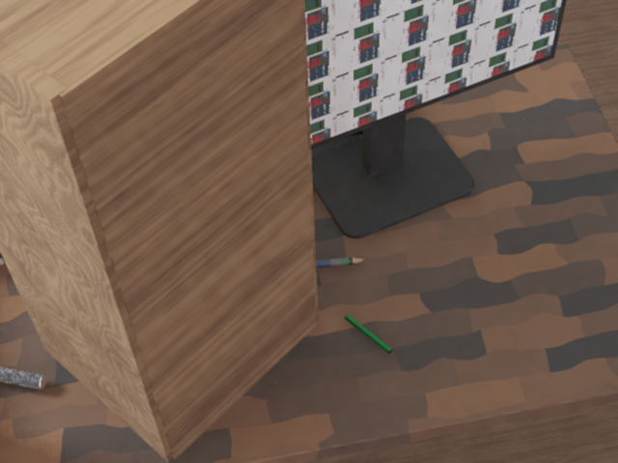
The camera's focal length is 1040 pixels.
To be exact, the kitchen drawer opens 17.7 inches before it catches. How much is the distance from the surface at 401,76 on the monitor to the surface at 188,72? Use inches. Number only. 22.1
